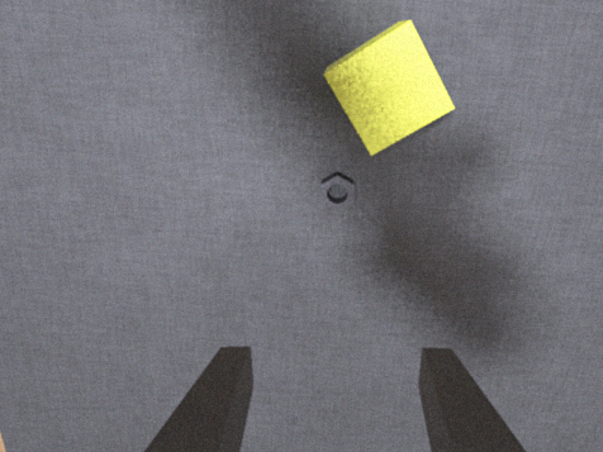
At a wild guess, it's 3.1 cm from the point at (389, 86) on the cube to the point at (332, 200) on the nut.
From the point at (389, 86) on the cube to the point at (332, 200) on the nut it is 11.2 cm.
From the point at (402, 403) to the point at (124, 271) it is 29.2 cm.
